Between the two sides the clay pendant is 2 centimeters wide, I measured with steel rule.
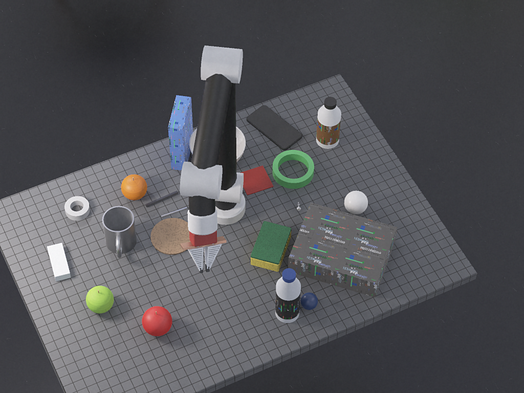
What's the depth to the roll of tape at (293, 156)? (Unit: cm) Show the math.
True span: about 10.0 cm
Endpoints: (273, 169), (313, 169)
Span in pixels = 313 - 273 = 40 px
Focal length: about 1340 px
Depth = focal length * true span / span in pixels = 1340 * 10.0 / 40 = 335.0 cm
